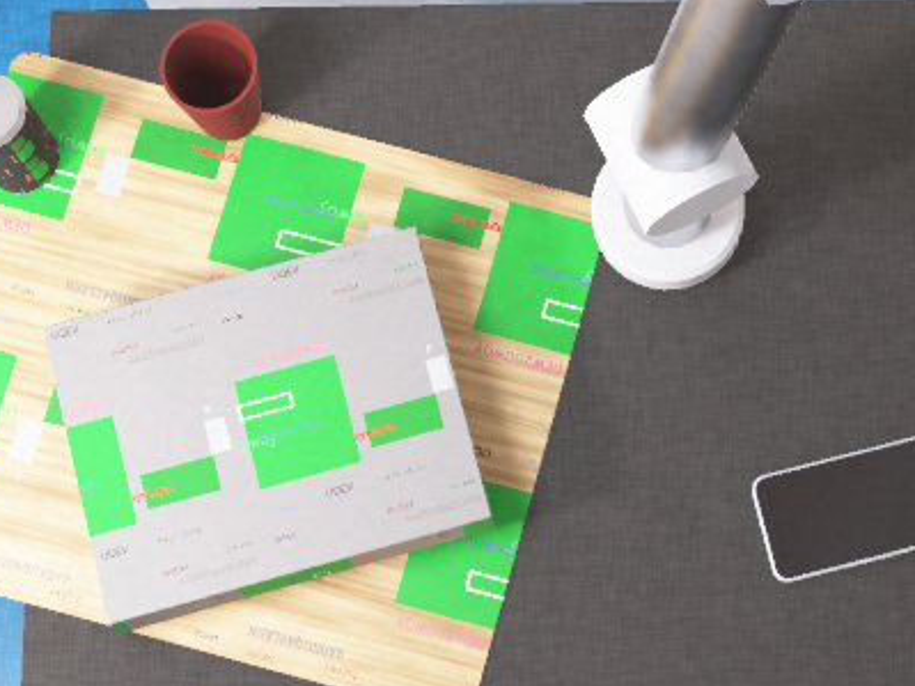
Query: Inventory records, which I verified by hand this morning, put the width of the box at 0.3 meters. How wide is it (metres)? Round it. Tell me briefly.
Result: 0.3 meters
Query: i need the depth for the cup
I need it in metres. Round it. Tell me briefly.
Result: 2.5 meters from the camera.
